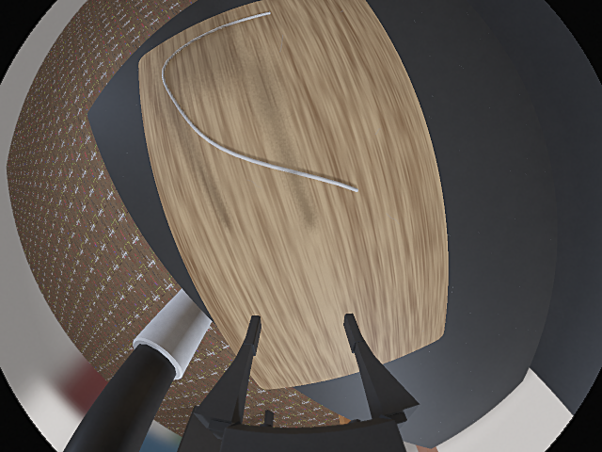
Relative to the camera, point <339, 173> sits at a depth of 17.4 cm.
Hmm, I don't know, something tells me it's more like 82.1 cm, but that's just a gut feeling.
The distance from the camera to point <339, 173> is 17.4 cm.
